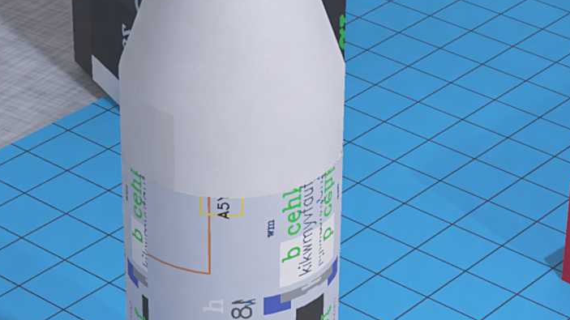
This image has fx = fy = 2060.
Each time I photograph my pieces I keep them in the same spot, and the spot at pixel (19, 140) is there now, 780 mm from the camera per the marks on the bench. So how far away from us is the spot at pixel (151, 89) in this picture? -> 521 mm.
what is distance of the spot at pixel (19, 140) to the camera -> 780 mm.
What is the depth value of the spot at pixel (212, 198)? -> 527 mm.
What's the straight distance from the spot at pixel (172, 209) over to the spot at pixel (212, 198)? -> 13 mm.
